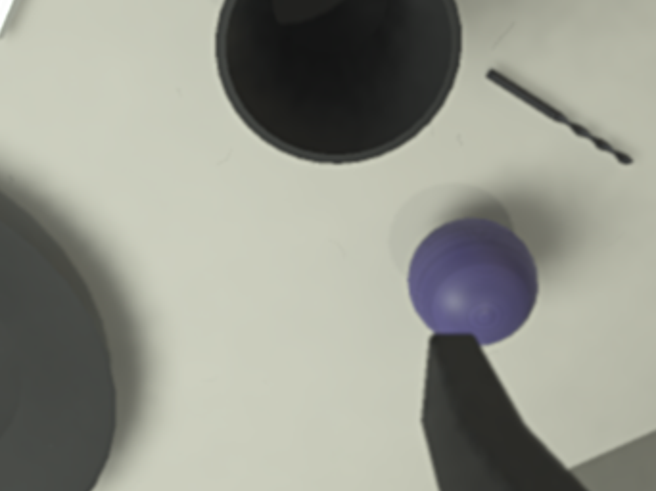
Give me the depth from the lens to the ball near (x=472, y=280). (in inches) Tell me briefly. 12 in from the camera.
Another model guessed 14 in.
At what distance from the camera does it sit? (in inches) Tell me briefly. 12 in from the camera.
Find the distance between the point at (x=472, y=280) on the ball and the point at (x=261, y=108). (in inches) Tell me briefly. Close to 4.3 in.
